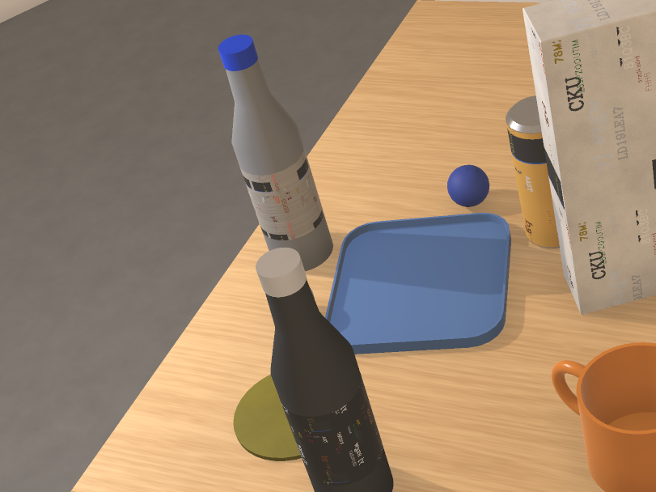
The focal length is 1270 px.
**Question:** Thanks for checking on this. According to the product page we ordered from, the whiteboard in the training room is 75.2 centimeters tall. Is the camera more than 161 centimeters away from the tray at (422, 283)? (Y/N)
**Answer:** N

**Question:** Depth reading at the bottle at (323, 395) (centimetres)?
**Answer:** 86.4 centimeters

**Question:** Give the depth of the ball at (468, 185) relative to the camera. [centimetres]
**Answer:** 117.3 centimeters

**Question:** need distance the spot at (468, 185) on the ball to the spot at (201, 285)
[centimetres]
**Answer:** 118.4 centimeters

